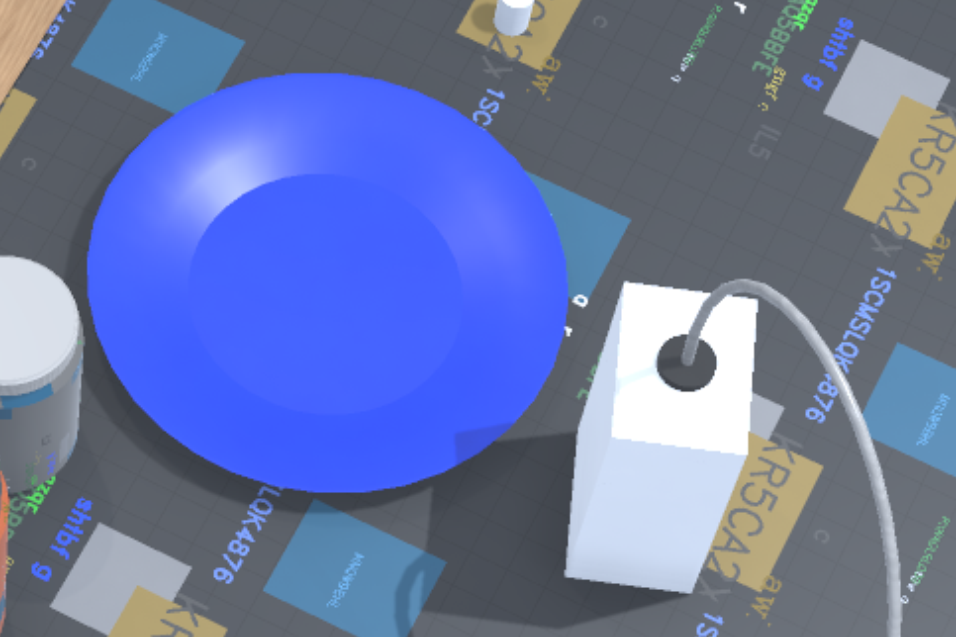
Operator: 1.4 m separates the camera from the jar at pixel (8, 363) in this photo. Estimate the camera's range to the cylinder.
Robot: roughly 1.56 m
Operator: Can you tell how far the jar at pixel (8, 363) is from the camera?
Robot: 1.4 m
